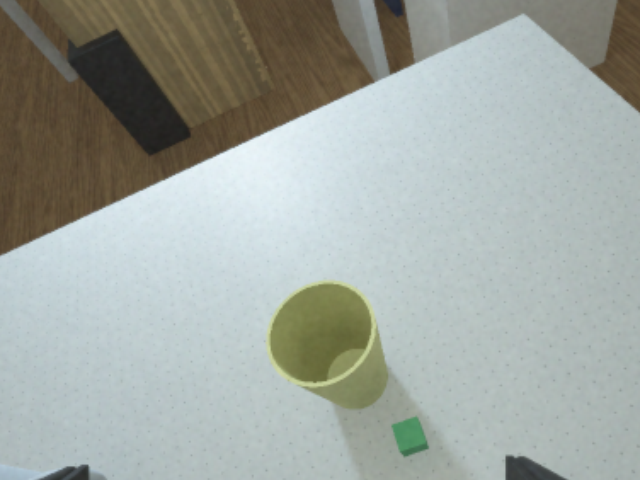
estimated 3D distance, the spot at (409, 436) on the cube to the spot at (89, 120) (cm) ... 245.2
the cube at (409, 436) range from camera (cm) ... 35.2
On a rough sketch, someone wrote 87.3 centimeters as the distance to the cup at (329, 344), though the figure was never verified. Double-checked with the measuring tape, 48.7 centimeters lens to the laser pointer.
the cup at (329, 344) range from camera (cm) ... 41.2
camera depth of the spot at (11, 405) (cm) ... 52.2
